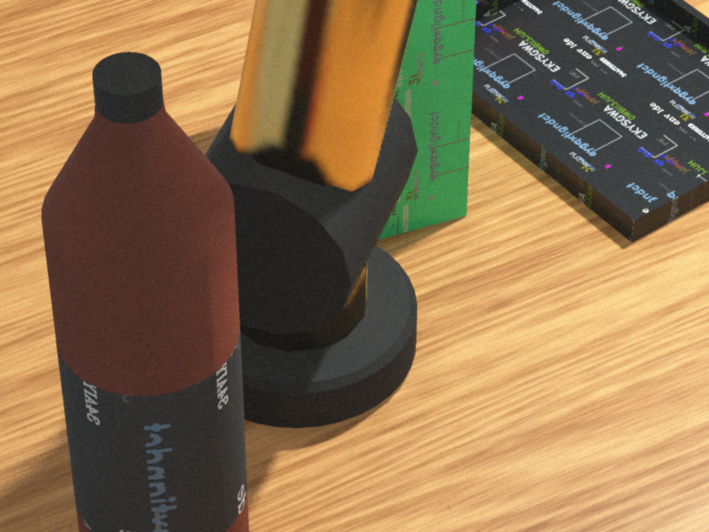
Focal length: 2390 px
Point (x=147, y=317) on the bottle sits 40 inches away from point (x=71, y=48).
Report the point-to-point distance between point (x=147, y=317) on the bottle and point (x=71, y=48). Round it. 40 inches
